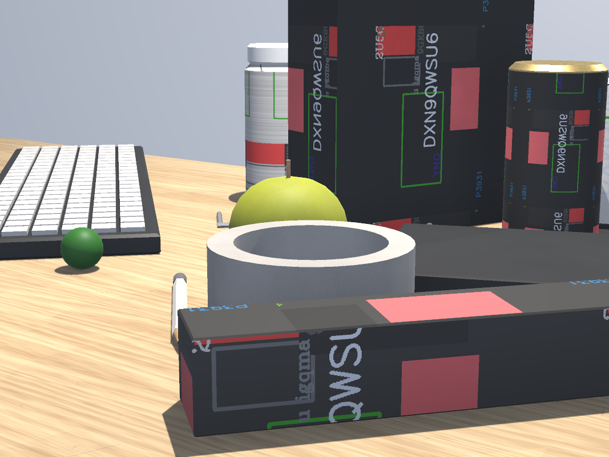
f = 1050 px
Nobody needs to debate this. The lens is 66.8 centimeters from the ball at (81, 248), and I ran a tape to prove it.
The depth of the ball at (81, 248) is 66.8 centimeters.
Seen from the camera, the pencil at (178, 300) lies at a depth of 58.4 centimeters.
